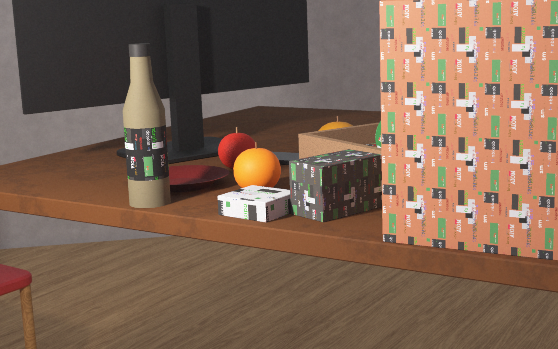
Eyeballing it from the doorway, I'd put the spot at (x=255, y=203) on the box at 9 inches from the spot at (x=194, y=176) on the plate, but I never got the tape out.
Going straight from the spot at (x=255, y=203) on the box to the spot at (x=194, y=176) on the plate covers 12 inches.
